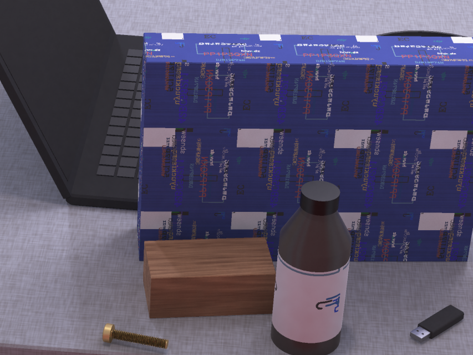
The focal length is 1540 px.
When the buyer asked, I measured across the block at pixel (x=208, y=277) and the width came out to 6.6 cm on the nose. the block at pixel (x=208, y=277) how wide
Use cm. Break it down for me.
Real size = 6.6 cm (as stated)
So the width is 6.6 cm.
